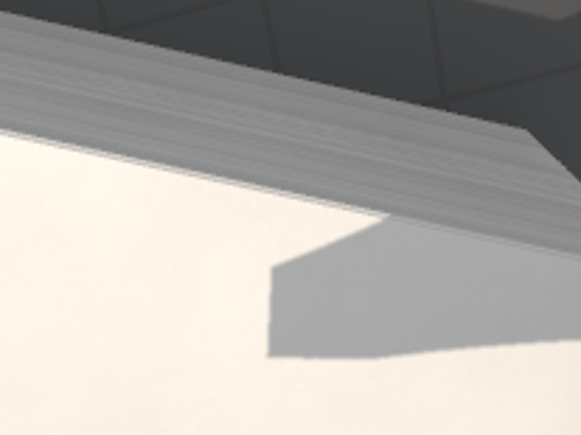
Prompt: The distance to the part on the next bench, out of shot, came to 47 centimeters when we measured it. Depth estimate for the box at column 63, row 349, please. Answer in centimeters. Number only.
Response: 17.2

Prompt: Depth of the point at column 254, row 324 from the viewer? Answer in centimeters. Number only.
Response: 17.4

